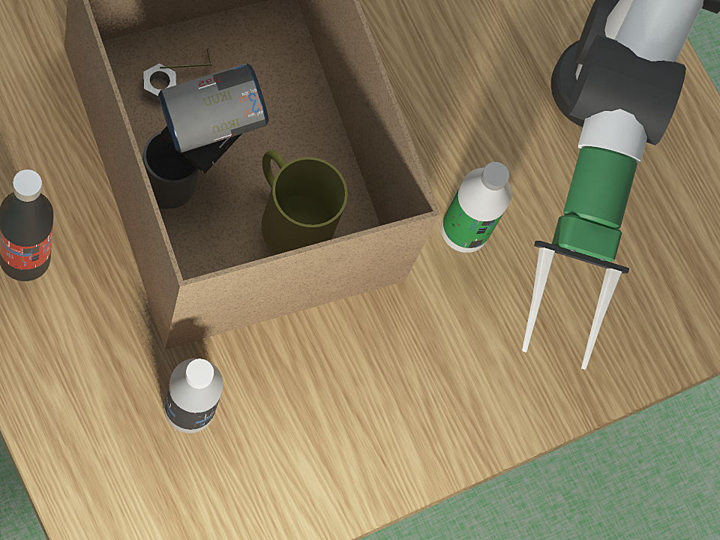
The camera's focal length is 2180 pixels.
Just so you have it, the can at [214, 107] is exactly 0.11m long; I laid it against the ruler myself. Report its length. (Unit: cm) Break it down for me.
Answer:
Physical size = 11.0 cm (given)
No estimate is needed, so the answer is 11.0 cm.
